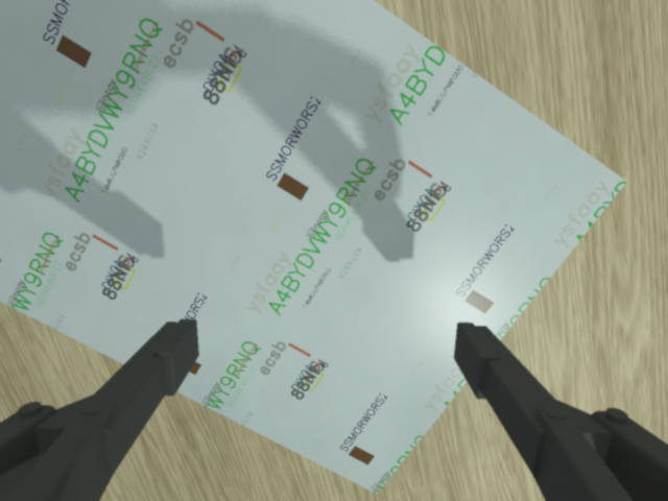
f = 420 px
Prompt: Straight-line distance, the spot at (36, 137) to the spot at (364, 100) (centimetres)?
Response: 14.8 cm

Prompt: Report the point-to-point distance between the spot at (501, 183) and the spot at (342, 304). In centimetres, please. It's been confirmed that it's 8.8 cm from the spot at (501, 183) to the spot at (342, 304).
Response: 8.8 cm

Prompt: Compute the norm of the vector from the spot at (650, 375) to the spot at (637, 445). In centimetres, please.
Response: 15.2 cm

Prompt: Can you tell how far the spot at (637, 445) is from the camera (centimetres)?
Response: 8.7 cm

